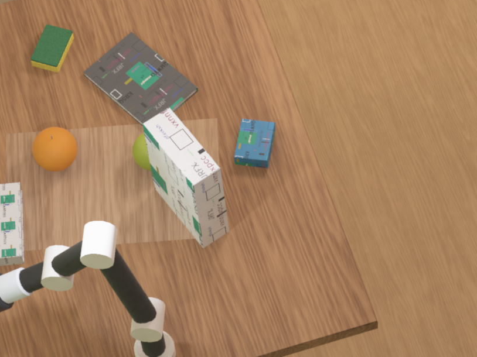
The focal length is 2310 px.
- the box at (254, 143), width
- 7 cm.
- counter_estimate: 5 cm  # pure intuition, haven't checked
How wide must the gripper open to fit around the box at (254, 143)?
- 7 cm.
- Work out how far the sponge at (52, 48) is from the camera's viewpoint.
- 445 cm.
